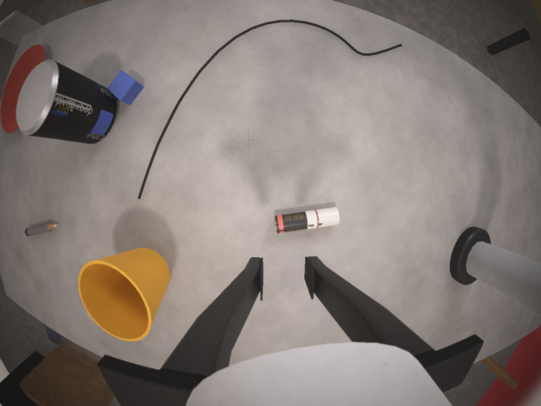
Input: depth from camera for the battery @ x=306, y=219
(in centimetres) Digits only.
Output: 22.3
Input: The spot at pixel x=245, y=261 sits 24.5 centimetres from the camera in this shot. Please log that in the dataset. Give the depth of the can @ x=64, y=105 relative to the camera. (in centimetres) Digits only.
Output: 13.1
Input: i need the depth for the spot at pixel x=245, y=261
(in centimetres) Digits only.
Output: 24.5
